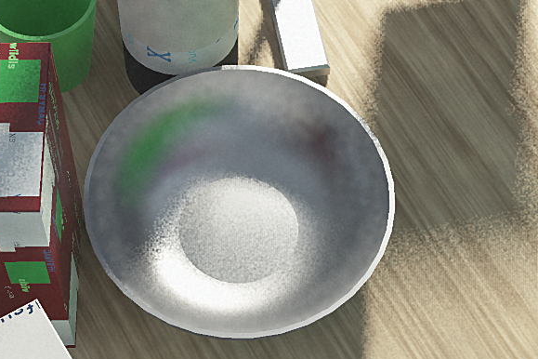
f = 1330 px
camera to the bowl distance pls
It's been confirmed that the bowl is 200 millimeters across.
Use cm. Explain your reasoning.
Actual span = 20.0 cm, as given
Edges: (83, 202), (394, 202)
Span in the image = 394 − 83 = 311 px
Distance = focal length × actual span ÷ span in the image = 1330 × 20.0 ÷ 311 = 85.5 cm
